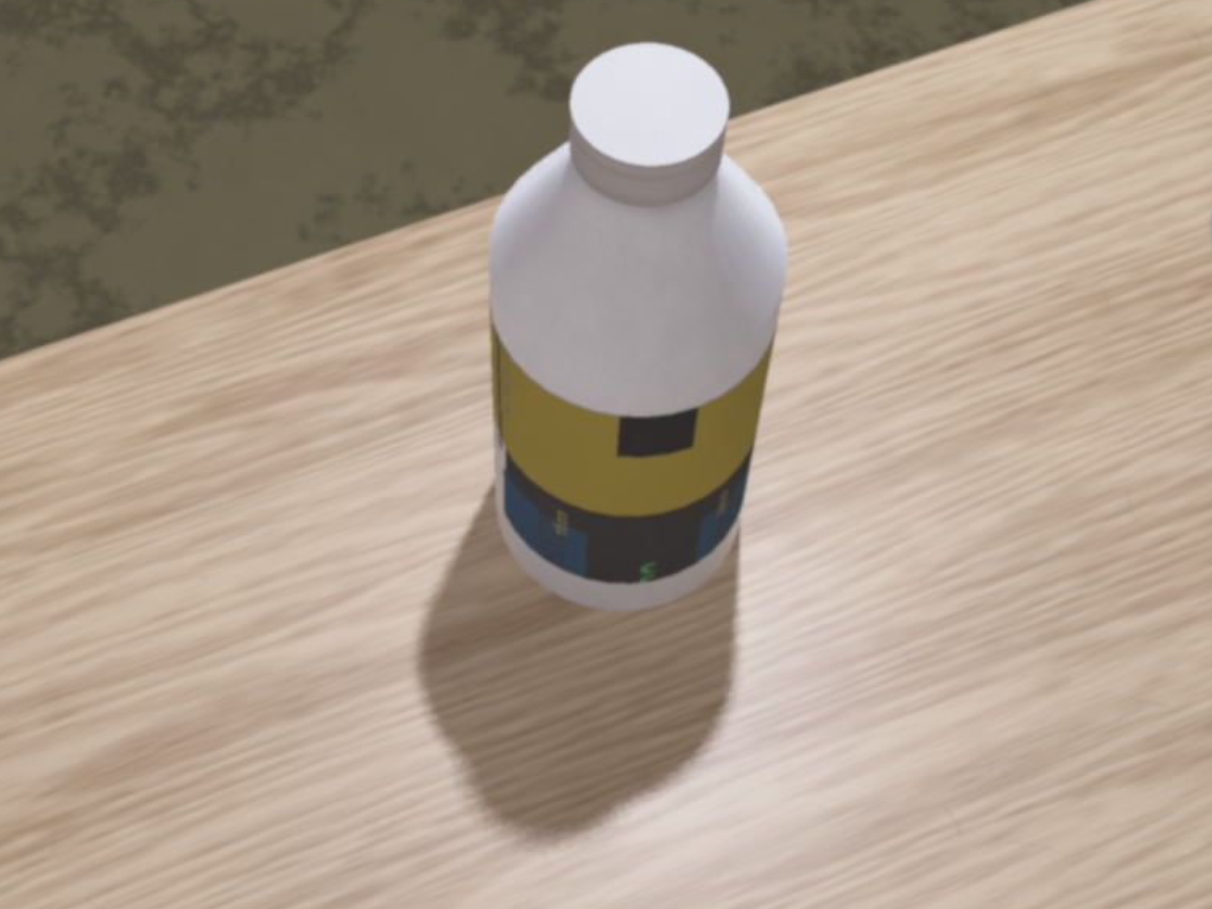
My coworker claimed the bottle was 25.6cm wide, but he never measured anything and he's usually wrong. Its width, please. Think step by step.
Depth ~ 41.1 cm
Endpoints: (490, 327), (775, 327)
Span in pixels = 775 - 490 = 285 px
Focal length ~ 1970 px
True span = depth * span in pixels / focal length = 41.1 * 285 / 1970 = 5.9 cm
